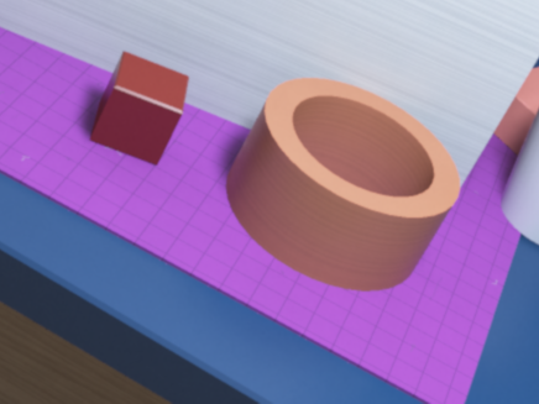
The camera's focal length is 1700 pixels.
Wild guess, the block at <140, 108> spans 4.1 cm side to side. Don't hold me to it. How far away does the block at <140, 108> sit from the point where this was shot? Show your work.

True size ~ 3.6 cm
Endpoints: (103, 94), (177, 123)
Size in pixels = sqrt((177 - 103)**2 + (123 - 94)**2) = 79 px
Depth = focal length * true size / size in pixels = 1700 * 3.6 / 79 = 77.5 cm
